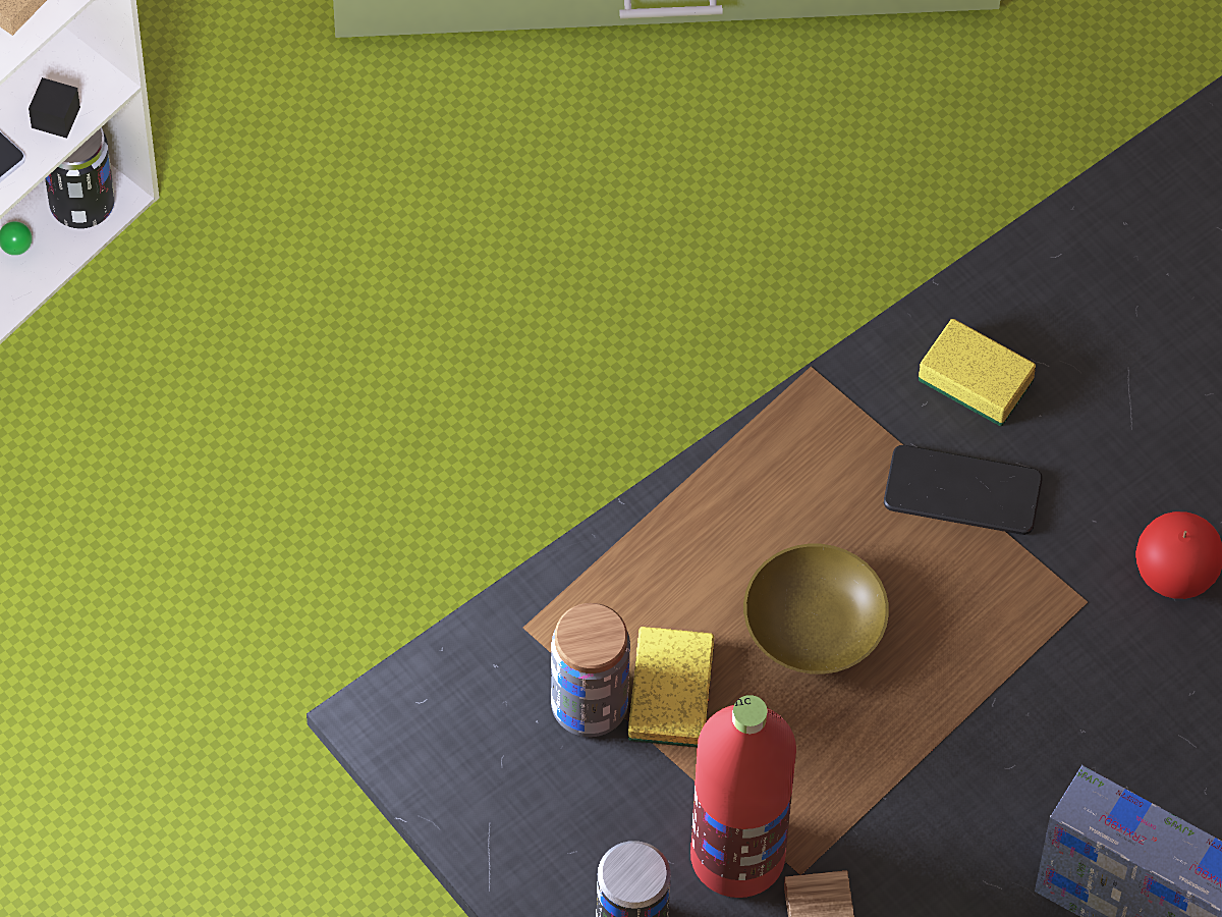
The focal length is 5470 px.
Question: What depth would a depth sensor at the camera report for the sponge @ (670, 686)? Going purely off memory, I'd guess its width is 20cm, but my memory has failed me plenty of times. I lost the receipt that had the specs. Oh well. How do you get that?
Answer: Real span ≈ 7.0 cm
Edge pixels: (634, 683), (708, 690)
Span in the image = √((708 − 634)² + (690 − 683)²) = 74 px
Depth = focal length × real span ÷ span in the image = 5470 × 7.0 ÷ 74 = 517.4 cm
